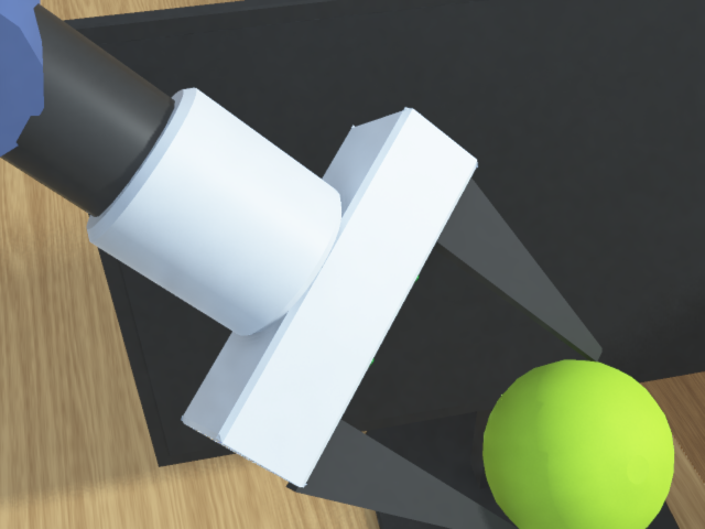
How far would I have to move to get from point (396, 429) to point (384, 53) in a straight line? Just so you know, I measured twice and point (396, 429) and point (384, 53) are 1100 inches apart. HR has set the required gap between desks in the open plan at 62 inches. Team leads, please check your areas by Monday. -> It looks closer to 16.3 inches, so I'd double-check that 1100 inches.
